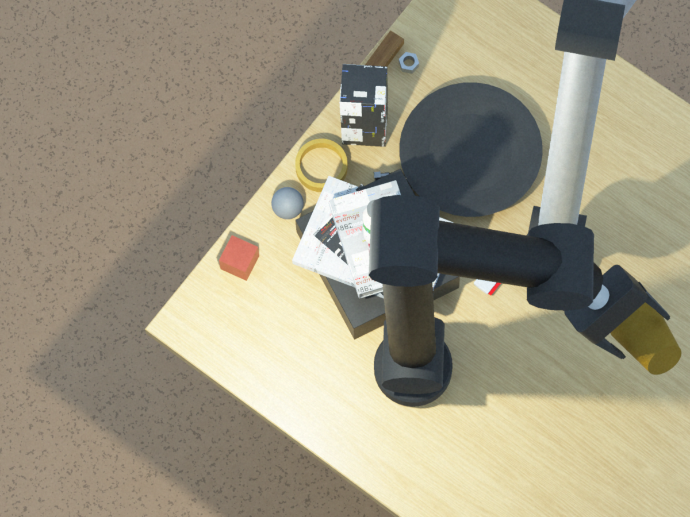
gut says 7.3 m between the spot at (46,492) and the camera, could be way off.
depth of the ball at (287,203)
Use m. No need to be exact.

5.3 m

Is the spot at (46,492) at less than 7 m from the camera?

yep

